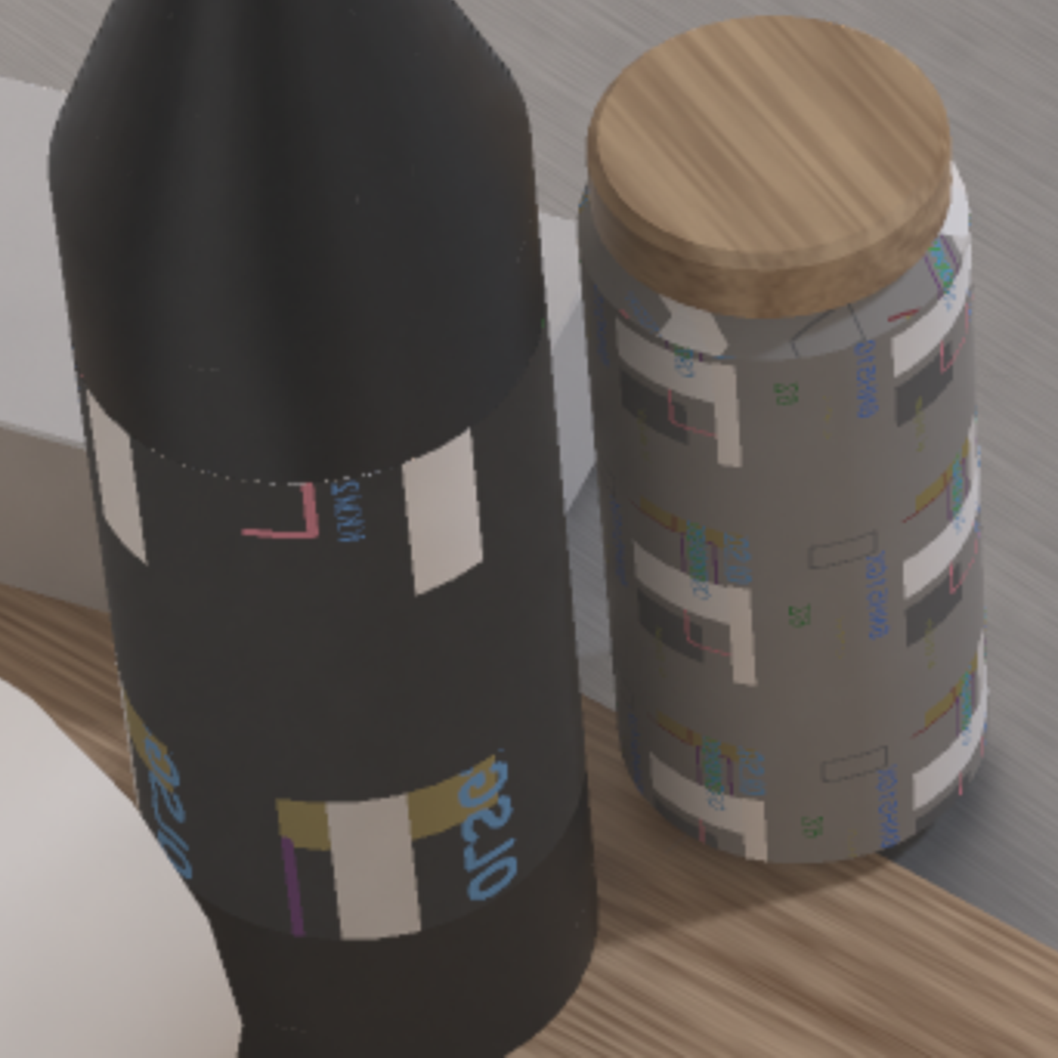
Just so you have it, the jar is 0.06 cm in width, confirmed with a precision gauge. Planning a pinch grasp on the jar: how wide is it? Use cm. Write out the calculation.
0.06 cm can't be right, so I'll go by the picture.
Distance from the camera ≈ 138.0 cm
Endpoints: (595, 455), (977, 423)
Span in pixels = √((977 − 595)² + (455 − 423)²) = 383 px
Focal length ≈ 8360 px
True span = distance from the camera × span in pixels ÷ focal length = 138.0 × 383 ÷ 8360 = 6.3 cm
